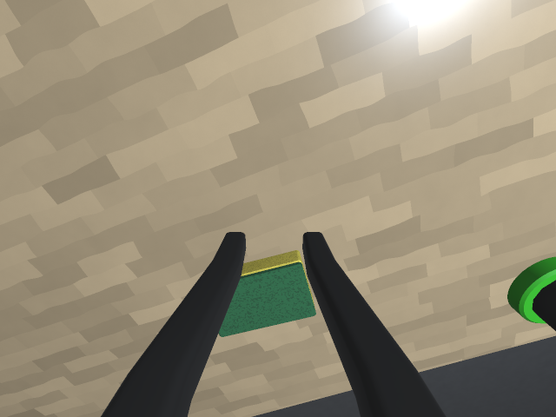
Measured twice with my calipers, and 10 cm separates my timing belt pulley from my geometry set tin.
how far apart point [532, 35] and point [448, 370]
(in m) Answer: 2.172m
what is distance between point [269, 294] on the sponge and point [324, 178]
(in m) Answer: 0.135m
